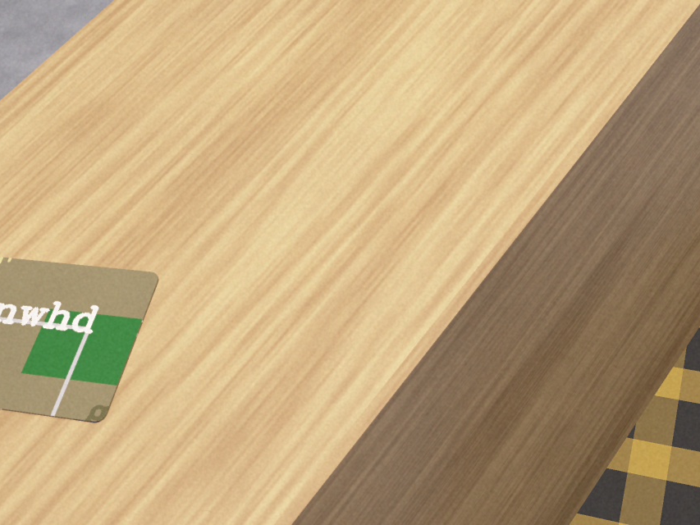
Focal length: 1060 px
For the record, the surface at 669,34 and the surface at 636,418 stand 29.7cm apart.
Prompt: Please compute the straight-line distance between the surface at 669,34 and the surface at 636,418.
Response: 29.7cm.

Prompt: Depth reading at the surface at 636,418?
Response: Roughly 60.4cm.

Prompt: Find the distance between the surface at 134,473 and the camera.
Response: Roughly 30cm.

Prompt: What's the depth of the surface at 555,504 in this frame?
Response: Roughly 53.2cm.

